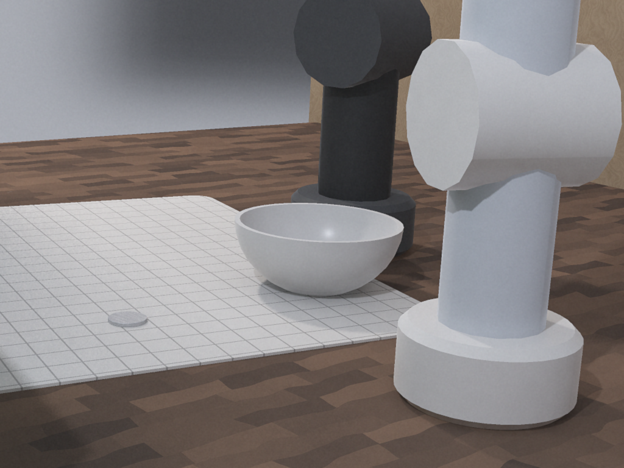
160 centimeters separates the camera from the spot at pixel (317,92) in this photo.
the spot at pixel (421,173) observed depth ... 57.3 centimeters
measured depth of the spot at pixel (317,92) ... 160 centimeters
